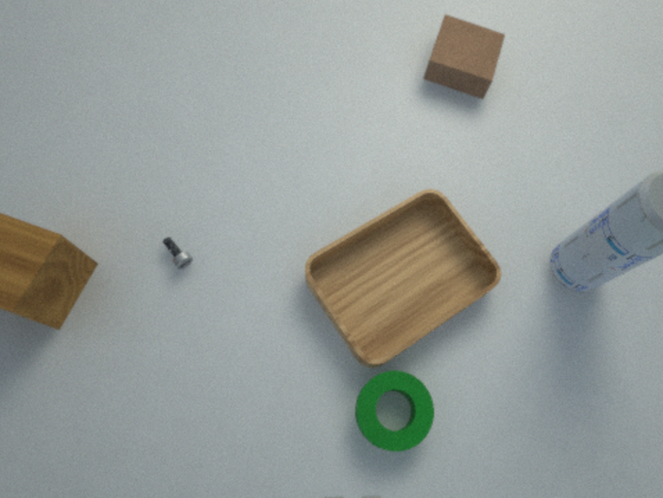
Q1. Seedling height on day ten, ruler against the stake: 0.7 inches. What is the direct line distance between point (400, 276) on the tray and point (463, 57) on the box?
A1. about 9.6 inches

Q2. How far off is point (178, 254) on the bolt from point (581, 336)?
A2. about 14.5 inches

